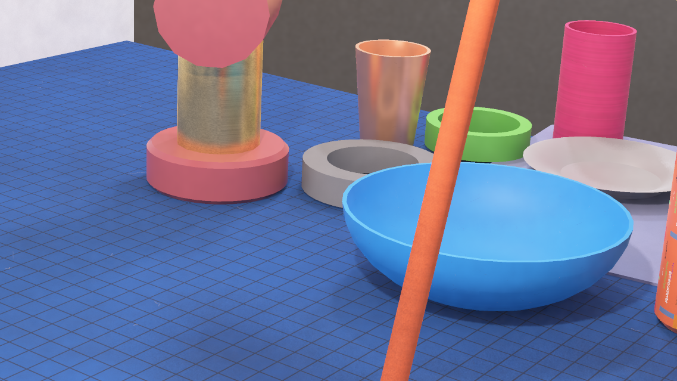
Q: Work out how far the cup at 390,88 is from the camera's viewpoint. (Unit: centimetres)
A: Roughly 115.6 cm.
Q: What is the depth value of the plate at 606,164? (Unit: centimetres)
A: 118.4 cm from the camera.
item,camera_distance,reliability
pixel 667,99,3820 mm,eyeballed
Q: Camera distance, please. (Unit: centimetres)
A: Pixel 667,99 sits about 407.4 cm away.
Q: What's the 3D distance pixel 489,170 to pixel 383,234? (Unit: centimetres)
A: ~10.4 cm
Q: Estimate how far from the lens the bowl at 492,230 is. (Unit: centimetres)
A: Depth: 98.6 cm.
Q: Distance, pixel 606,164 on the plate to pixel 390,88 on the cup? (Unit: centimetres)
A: Somewhere around 20.7 cm.
